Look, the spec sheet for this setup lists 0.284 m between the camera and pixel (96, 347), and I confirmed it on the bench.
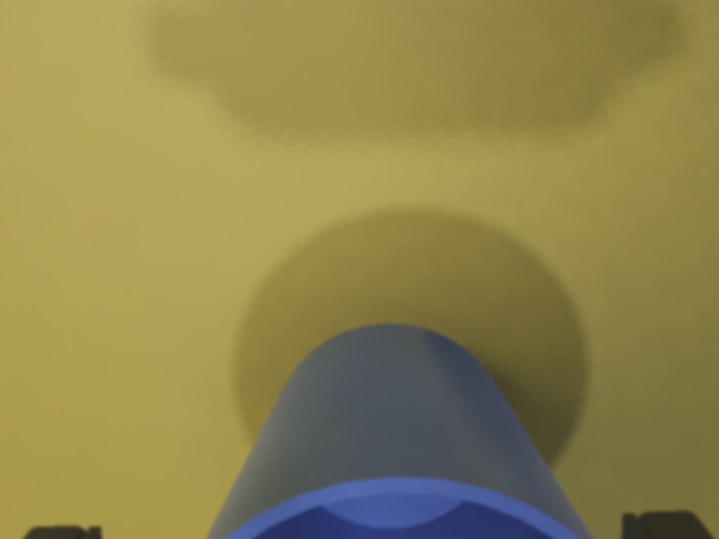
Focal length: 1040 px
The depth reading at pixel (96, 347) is 0.284 m.
